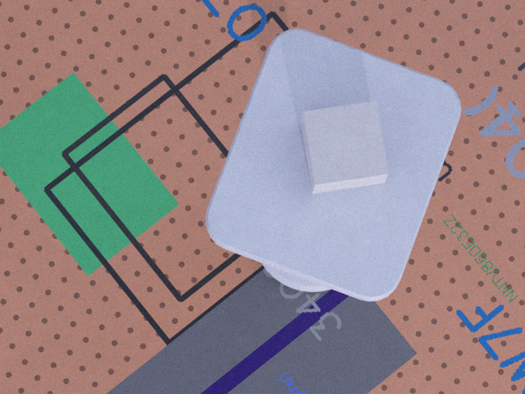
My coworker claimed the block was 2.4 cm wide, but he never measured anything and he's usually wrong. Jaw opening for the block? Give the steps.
Distance from the camera ≈ 97.1 cm
Endpoints: (305, 153), (383, 141)
Size in the image = sqrt((383 - 305)^2 + (153 - 141)^2) = 79 px
Focal length ≈ 2520 px
Actual size = distance from the camera * size in the image / focal length = 97.1 * 79 / 2520 = 3.0 cm
